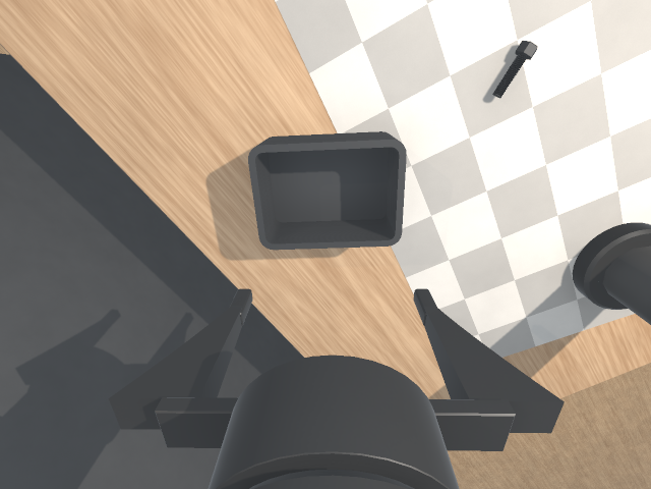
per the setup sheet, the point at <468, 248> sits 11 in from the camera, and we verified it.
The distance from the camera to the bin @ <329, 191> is 10.2 in.
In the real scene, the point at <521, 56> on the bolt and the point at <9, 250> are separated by 18.1 in, point to point.
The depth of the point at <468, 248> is 11 in.
